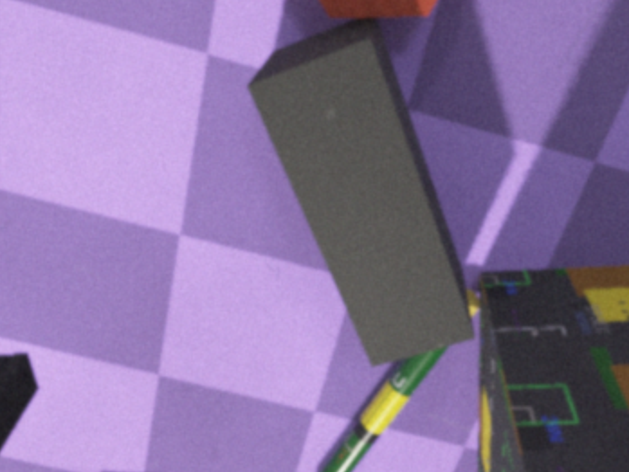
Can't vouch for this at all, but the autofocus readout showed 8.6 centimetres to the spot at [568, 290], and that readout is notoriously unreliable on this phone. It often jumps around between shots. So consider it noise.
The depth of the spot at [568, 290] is 16.1 centimetres.
